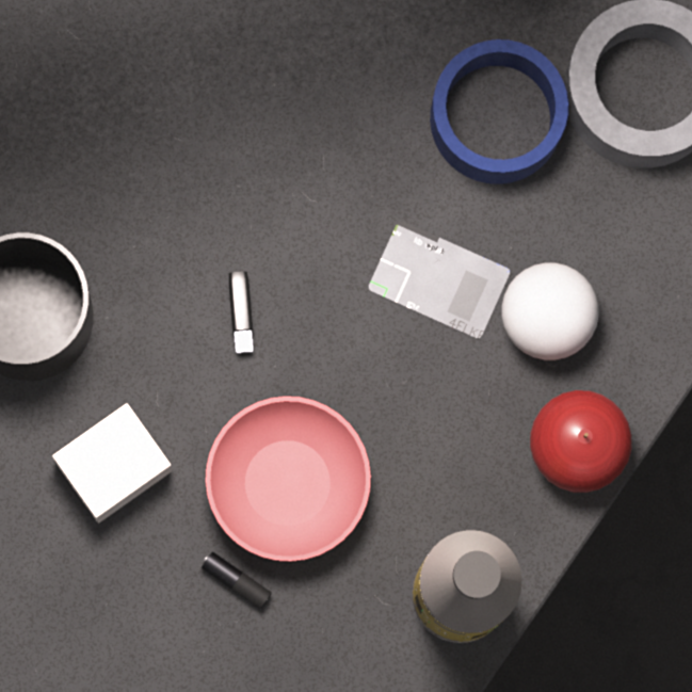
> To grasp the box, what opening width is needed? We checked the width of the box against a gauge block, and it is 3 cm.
For the box, the width is 3 cm.
